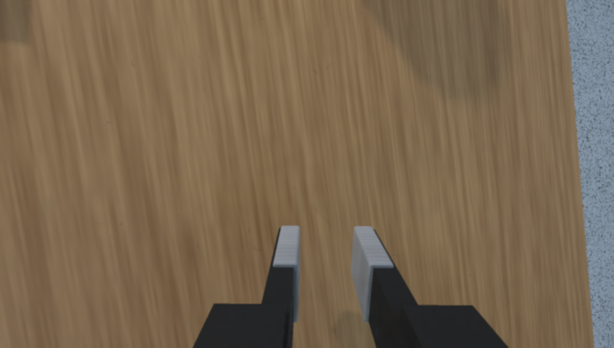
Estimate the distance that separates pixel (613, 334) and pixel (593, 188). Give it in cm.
Approximately 90.1 cm
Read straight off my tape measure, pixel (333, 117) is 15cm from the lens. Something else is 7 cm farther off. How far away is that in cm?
22 cm
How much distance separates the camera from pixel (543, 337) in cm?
Approximately 19.9 cm
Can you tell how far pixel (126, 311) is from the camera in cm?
Approximately 12.2 cm
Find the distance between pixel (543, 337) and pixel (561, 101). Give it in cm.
Approximately 20 cm
